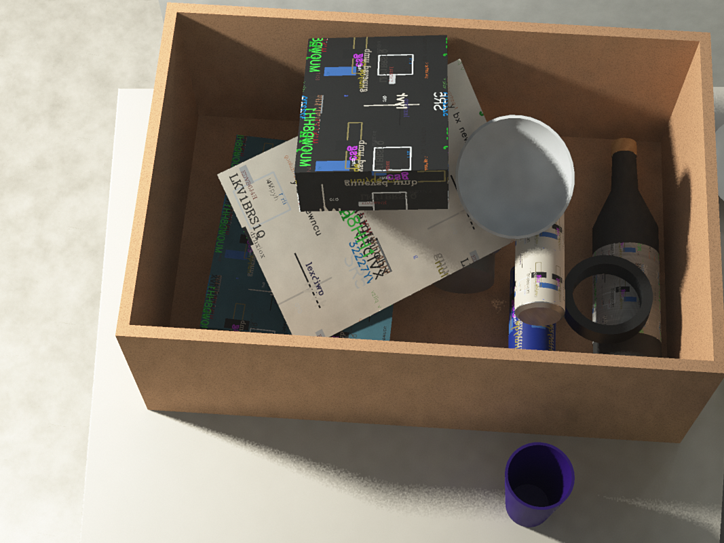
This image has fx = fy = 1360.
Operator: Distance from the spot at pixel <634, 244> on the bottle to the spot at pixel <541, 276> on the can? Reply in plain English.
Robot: The distance from the spot at pixel <541, 276> on the can to the spot at pixel <634, 244> on the bottle is 0.16 m.
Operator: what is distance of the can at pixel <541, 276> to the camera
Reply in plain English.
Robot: The can at pixel <541, 276> sits 1.44 m from the camera.
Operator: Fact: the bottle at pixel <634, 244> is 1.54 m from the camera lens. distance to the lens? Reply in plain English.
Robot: The z-distance from the camera to the bottle at pixel <634, 244> is 1.54 m.
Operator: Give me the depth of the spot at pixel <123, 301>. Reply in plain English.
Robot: The spot at pixel <123, 301> is at a depth of 1.36 m.
